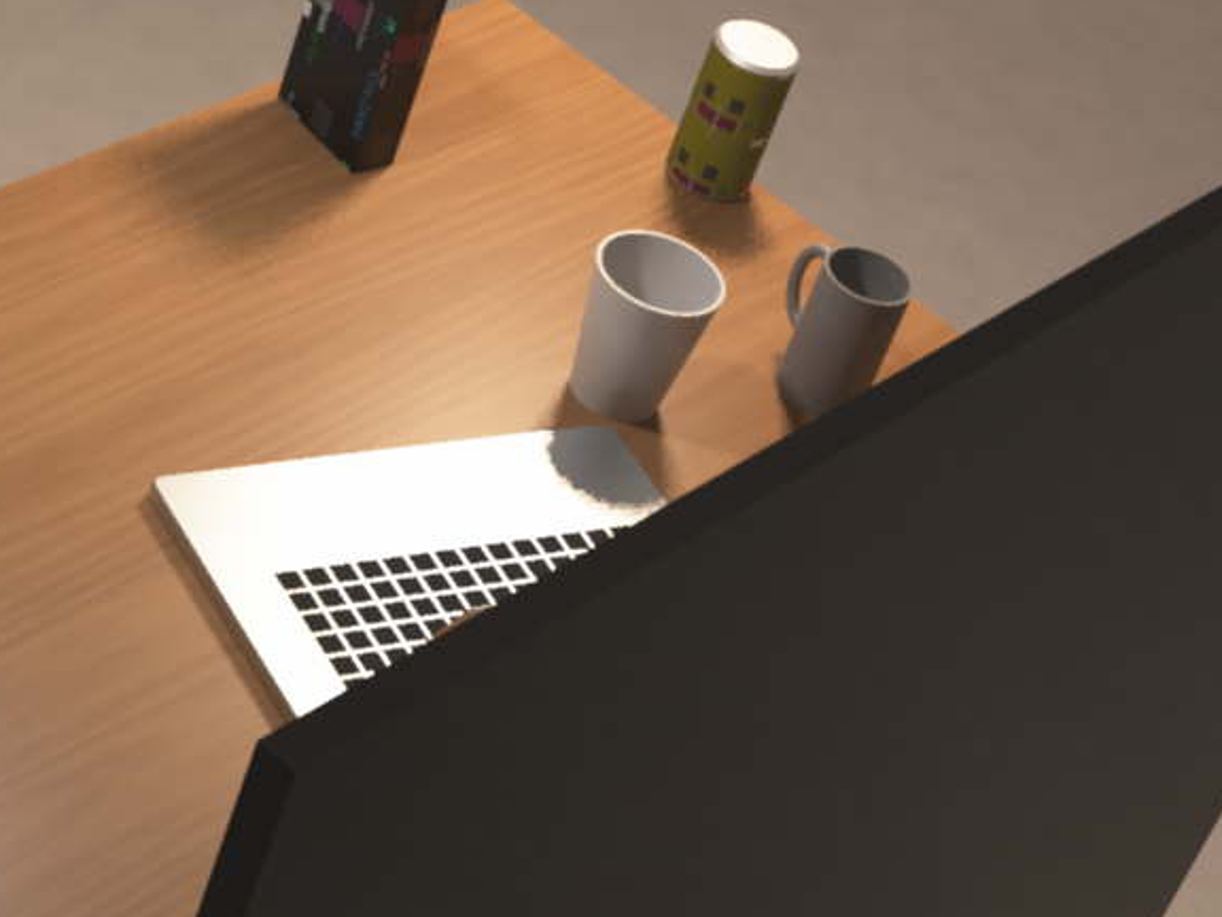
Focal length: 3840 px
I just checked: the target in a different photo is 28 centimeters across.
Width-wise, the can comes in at 6 centimeters.
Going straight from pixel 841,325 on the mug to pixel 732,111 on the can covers 24 centimeters.
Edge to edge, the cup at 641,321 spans 8 centimeters.
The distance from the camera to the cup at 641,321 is 254 centimeters.
